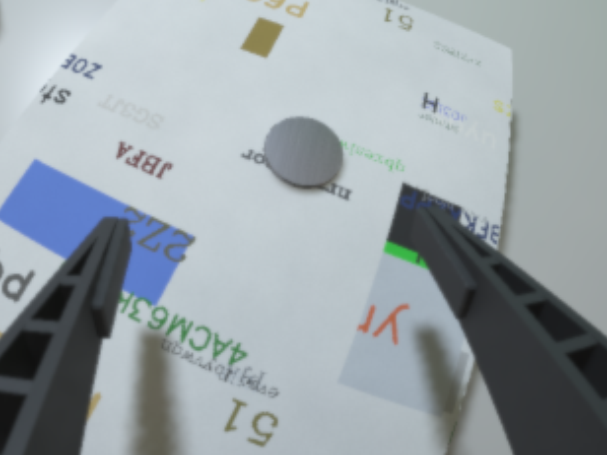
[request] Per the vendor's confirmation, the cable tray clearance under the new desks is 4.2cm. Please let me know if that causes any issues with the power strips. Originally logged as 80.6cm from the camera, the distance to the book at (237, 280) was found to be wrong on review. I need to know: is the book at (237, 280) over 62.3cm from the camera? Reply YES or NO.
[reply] NO
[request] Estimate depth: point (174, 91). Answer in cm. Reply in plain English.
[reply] About 14.6cm from the camera.
